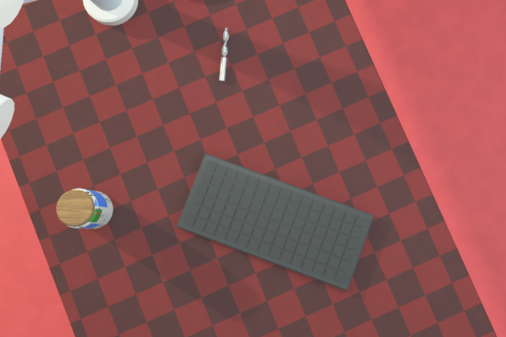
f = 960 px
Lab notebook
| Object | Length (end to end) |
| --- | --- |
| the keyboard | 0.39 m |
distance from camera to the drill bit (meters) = 2.14
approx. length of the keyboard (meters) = 0.39
